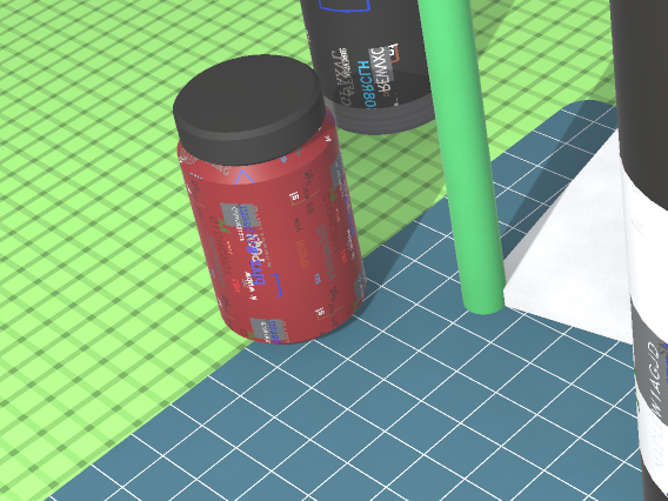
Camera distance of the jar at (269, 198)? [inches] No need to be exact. Roughly 23 in.
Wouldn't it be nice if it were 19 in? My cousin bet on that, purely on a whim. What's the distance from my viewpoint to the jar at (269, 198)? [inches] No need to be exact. Roughly 23 in.
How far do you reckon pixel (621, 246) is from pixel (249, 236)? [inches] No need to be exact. Roughly 6 in.
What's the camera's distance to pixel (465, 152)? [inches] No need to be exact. Roughly 23 in.
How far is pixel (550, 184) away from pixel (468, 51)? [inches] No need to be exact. Roughly 6 in.
